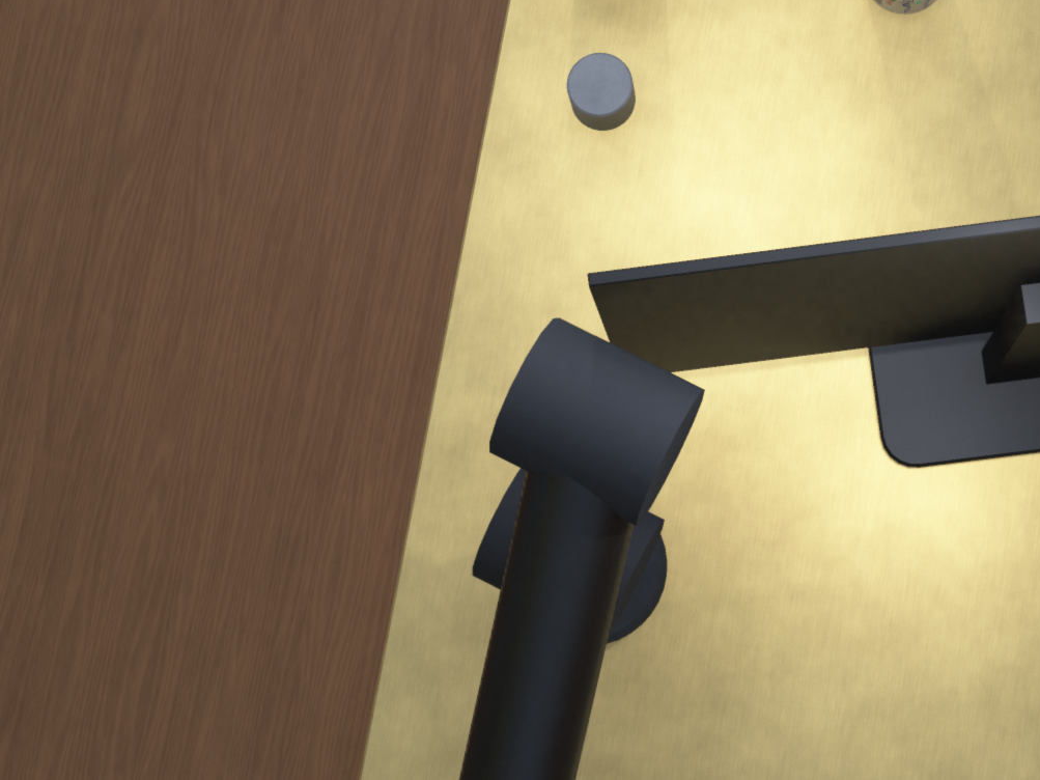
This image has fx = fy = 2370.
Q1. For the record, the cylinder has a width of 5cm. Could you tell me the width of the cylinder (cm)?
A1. 5cm

